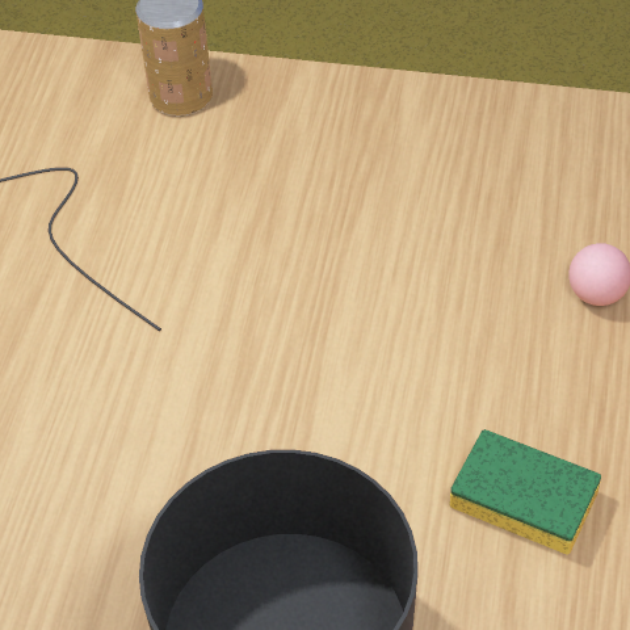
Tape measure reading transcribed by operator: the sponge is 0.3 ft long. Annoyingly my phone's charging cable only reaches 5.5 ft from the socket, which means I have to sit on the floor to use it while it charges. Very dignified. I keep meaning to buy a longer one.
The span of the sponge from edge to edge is 0.2 ft.
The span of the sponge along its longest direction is 0.3 ft.
